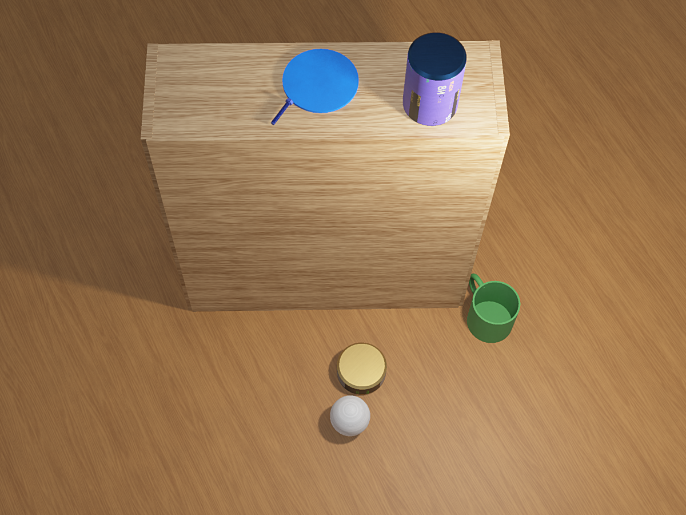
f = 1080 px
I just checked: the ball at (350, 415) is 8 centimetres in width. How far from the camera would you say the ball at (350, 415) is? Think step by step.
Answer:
True size = 8.0 cm, as given
Opposite edges: (330, 415), (369, 415)
Size in the image = 369 - 330 = 39 px
Distance = focal length * true size / size in the image = 1080 * 8.0 / 39 = 221.5 cm
